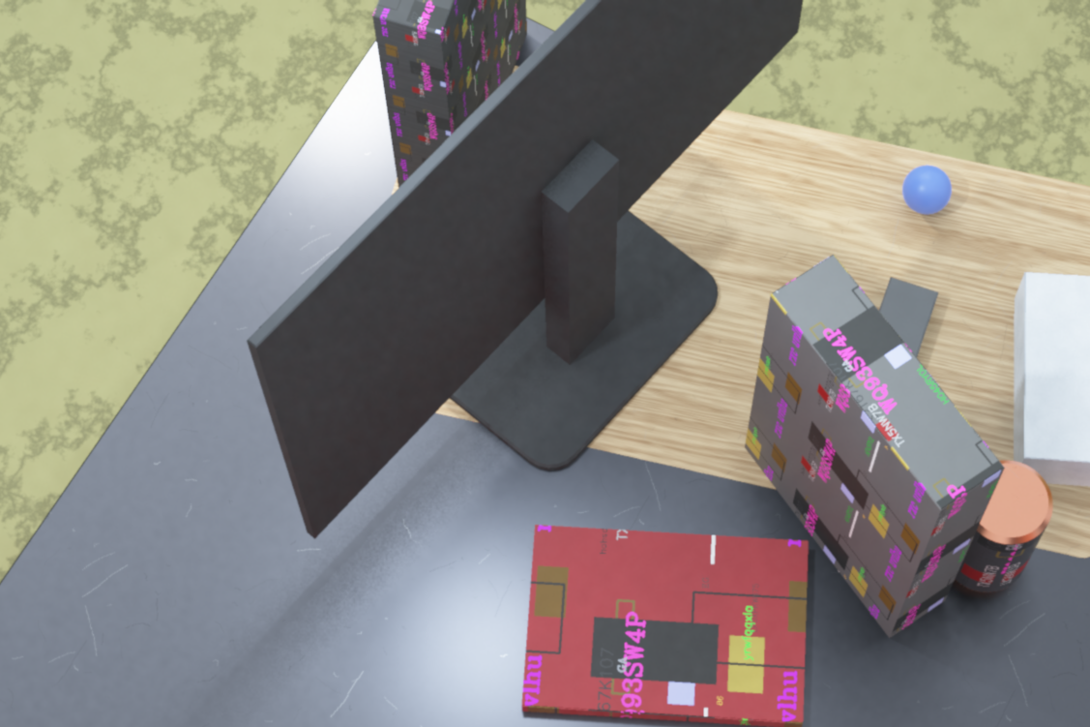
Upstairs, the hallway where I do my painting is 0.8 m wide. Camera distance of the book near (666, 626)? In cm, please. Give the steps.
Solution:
Actual size ≈ 14.7 cm
Edges: (661, 719), (673, 534)
Size in pixels = √((673 − 661)² + (719 − 534)²) = 185 px
Focal length ≈ 2430 px
Depth = focal length × actual size ÷ size in pixels = 2430 × 14.7 ÷ 185 = 193.1 cm
